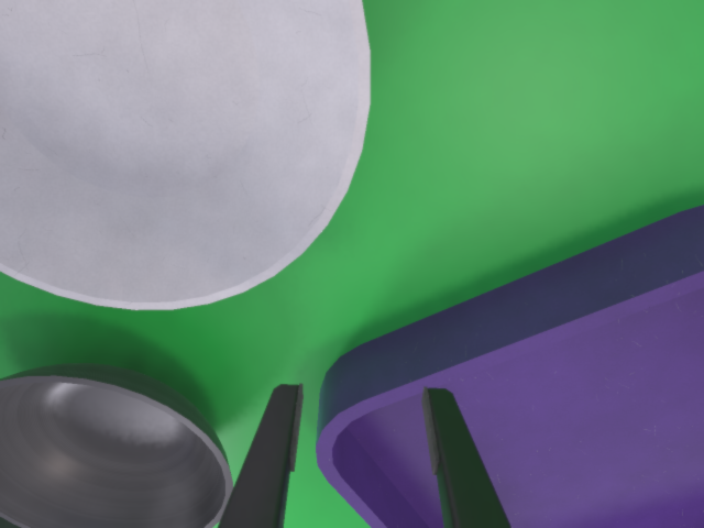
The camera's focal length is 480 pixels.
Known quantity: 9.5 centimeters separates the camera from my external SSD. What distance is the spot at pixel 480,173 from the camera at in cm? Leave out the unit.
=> 15.7
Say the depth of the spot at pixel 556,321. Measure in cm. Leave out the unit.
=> 15.4
